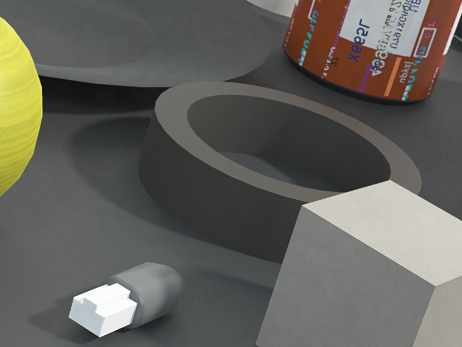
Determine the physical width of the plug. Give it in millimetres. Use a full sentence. The physical width of the plug comes out to 16 mm.
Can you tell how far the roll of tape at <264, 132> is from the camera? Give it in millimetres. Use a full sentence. The distance from the camera to the roll of tape at <264, 132> is 564 mm.
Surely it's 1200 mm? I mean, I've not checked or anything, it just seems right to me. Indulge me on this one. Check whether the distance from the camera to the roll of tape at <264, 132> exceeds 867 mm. no
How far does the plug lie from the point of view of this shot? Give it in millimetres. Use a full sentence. The scene depth at the plug is 417 mm.
